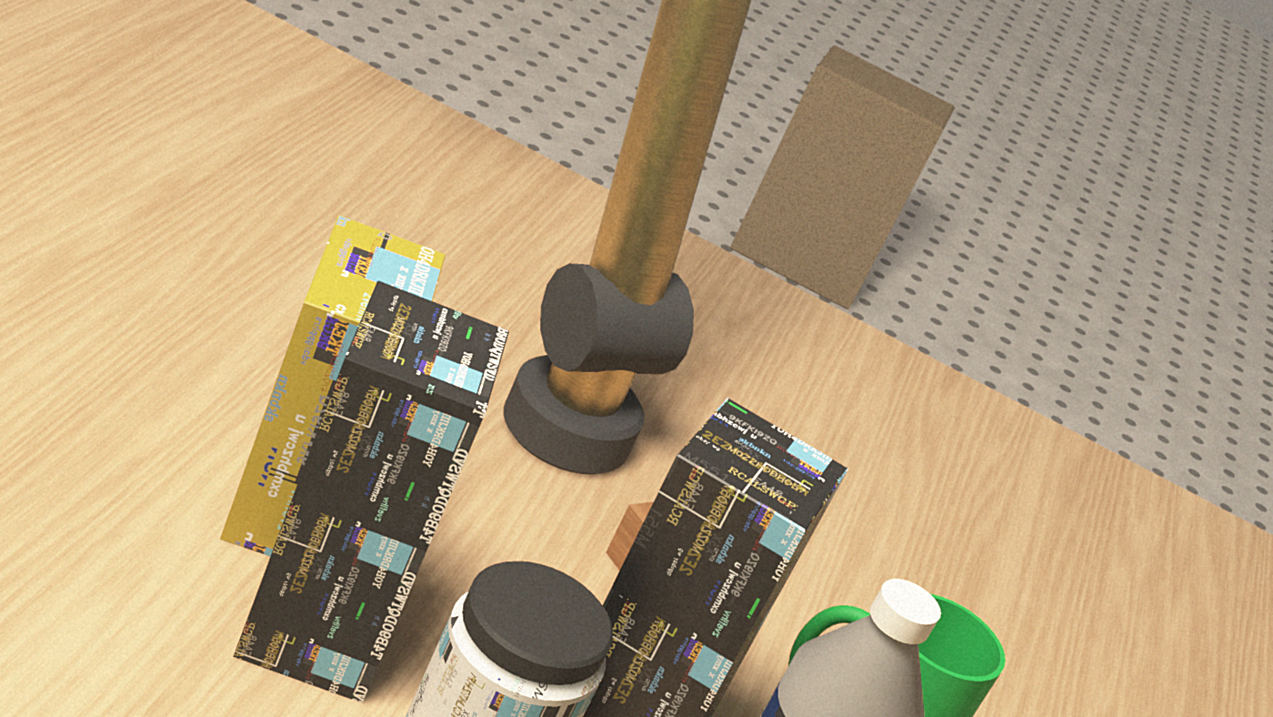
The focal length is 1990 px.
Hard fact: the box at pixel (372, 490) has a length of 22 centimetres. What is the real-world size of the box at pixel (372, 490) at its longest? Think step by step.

Real size ≈ 22.0 cm (your figure)
There's nothing to calculate: the length is 22.0 cm.
